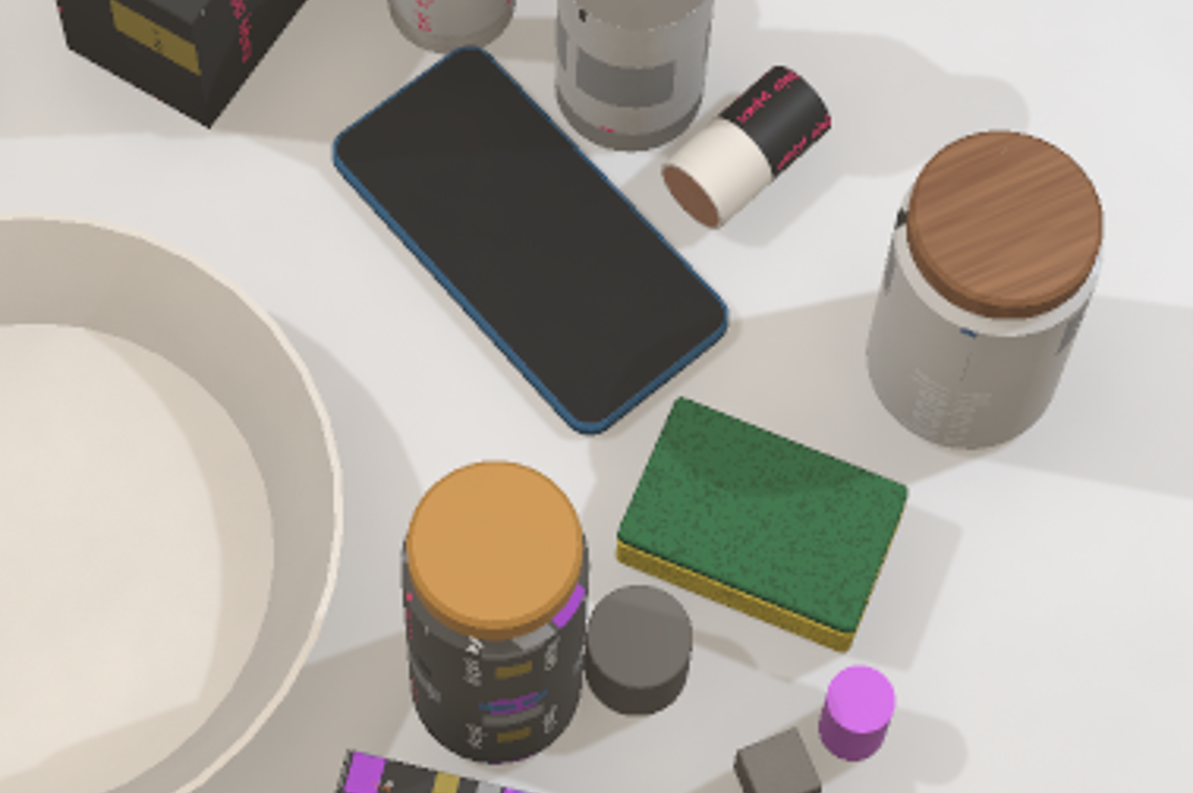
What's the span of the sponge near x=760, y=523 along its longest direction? Around 9.1 centimeters, longest side.
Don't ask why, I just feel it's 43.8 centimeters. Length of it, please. 9.1 centimeters or so.
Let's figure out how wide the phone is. It's about 7.5 centimeters across.
